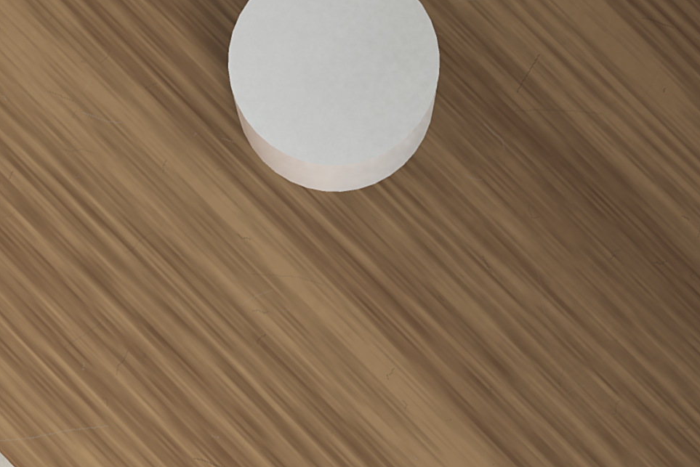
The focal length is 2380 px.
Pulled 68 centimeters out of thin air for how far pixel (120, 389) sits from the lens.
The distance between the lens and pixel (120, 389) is 64 centimeters.
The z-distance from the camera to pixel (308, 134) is 61 centimeters.
